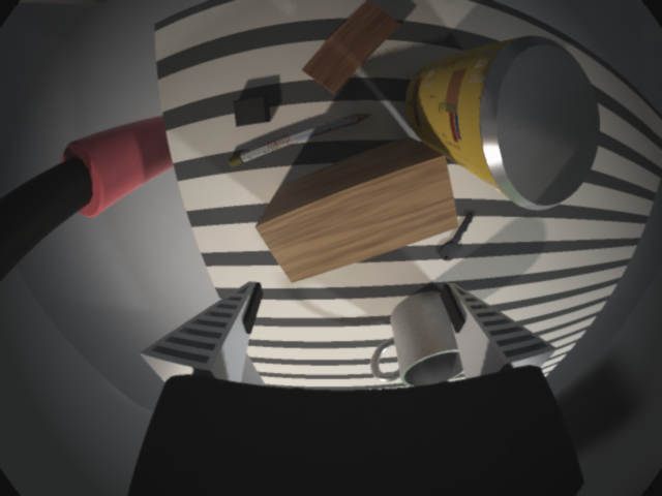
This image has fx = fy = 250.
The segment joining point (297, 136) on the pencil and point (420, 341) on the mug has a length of 19.9 centimetres.
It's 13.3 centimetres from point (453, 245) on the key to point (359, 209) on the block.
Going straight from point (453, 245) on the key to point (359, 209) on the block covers 13.3 centimetres.
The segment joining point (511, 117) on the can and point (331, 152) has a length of 13.3 centimetres.
